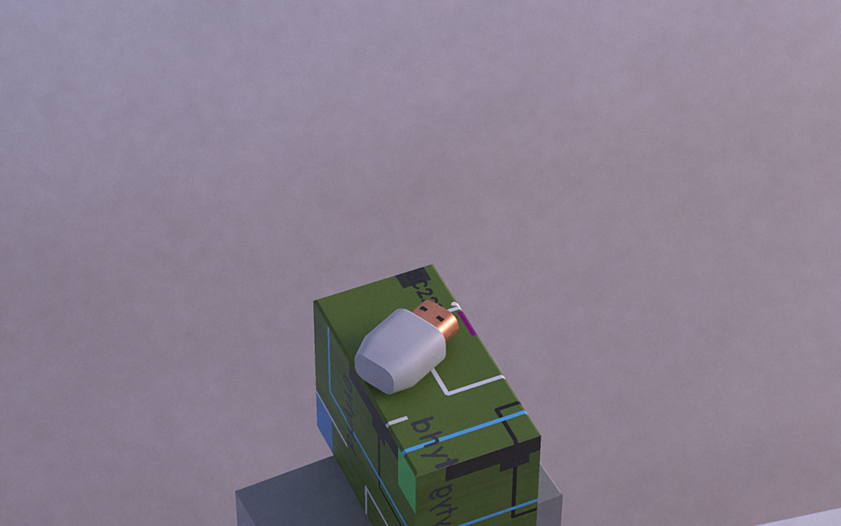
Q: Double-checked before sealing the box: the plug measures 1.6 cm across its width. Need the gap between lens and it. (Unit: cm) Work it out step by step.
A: Real size ~ 1.6 cm (as stated)
Edge pixels: (384, 320), (429, 371)
Size in pixels = sqrt((429 - 384)**2 + (371 - 320)**2) = 68 px
Focal length ~ 2740 px
Distance = focal length * real size / size in pixels = 2740 * 1.6 / 68 = 64.5 cm
